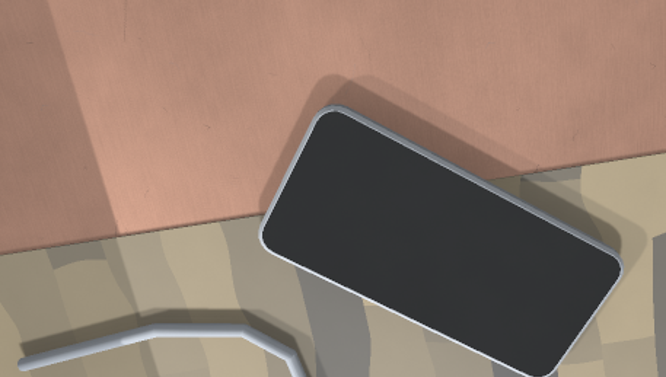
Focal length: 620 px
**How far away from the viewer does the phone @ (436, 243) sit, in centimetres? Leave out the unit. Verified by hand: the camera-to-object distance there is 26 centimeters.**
26

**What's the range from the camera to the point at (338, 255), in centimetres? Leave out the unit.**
26.8

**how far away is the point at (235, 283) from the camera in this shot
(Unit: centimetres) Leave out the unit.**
28.7

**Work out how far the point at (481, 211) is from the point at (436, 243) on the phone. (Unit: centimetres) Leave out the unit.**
2.4

